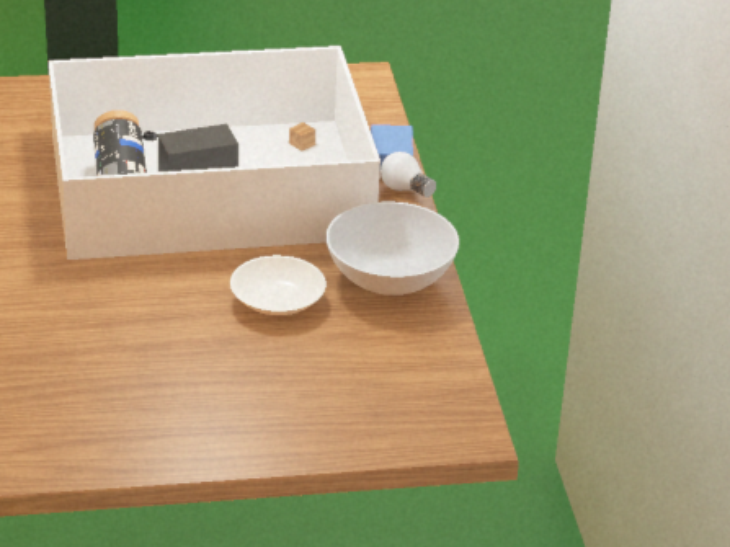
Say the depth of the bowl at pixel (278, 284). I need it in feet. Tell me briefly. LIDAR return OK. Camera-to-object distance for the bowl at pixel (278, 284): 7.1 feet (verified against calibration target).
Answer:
7.1 feet.
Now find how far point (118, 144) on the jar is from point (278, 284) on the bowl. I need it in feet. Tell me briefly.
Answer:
Straight line: 0.8 feet.
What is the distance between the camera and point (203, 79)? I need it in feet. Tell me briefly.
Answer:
It's 7.8 feet away.
